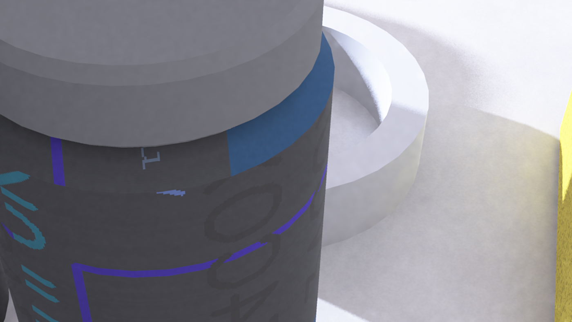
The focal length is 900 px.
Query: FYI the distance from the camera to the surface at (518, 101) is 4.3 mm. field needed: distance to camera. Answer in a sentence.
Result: I think there's been a mix-up: it looks like 319 mm, not 4.3 mm.
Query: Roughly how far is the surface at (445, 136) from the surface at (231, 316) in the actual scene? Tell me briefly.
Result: ~163 mm
